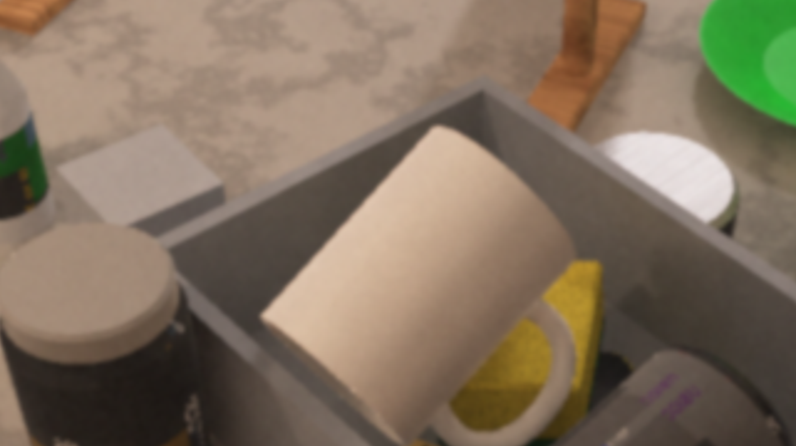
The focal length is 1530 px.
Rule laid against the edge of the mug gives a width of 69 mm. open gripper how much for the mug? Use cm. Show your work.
Physical size = 6.9 cm (from the question)
There's nothing to calculate: the width is 6.9 cm.
